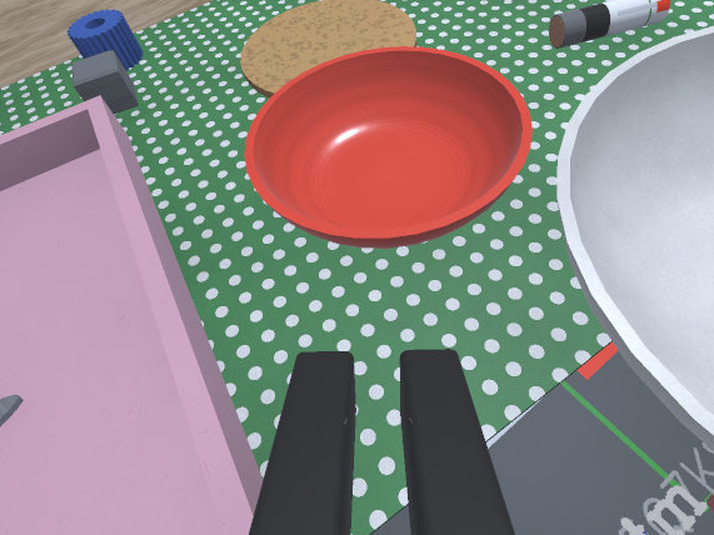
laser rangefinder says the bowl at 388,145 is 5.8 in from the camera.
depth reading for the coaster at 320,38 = 7.5 in.
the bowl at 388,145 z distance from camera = 5.8 in.
